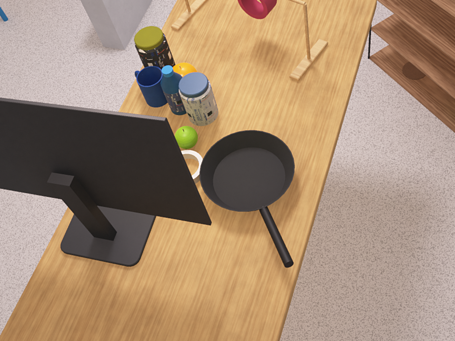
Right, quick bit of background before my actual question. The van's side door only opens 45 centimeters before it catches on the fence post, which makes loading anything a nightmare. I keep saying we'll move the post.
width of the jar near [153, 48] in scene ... 8.6 centimeters
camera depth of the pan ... 144 centimeters
